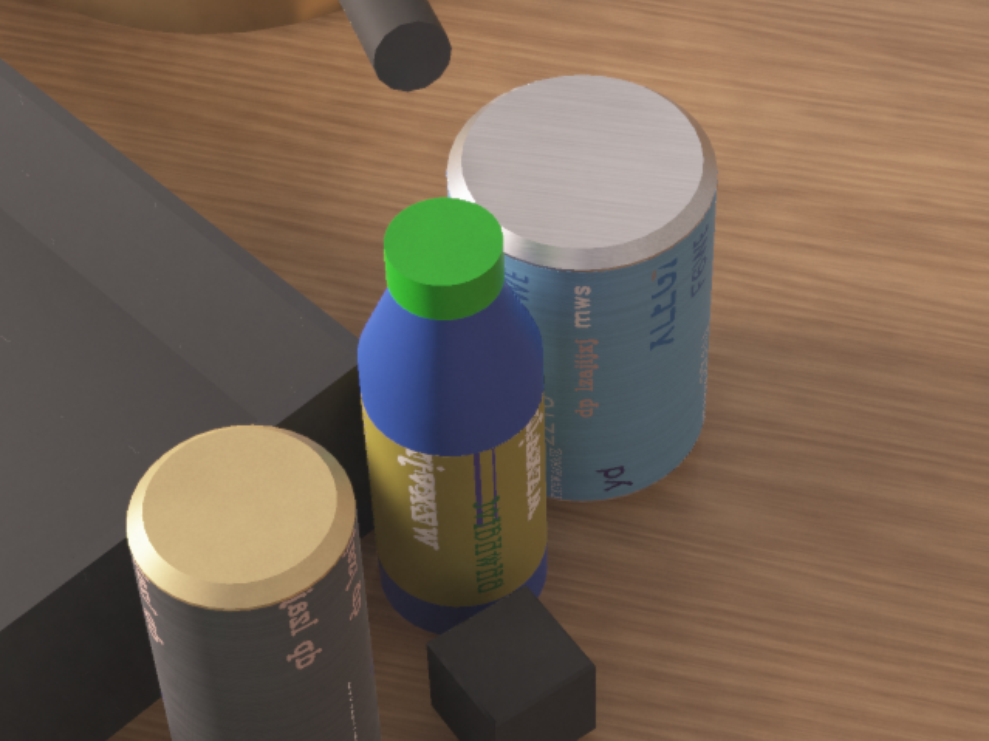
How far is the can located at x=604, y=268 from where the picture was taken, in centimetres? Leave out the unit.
69.6

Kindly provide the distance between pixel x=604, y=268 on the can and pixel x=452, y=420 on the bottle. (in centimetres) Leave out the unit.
6

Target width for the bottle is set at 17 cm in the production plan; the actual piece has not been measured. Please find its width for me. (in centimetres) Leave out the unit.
4.7

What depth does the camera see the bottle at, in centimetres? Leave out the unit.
67.3

